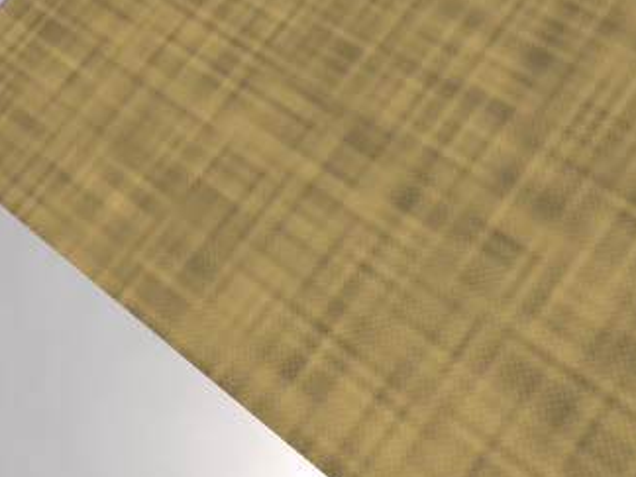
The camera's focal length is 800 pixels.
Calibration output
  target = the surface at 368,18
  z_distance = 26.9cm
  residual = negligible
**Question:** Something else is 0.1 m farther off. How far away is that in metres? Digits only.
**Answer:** 0.369

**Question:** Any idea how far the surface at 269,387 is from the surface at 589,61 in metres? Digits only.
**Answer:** 0.14

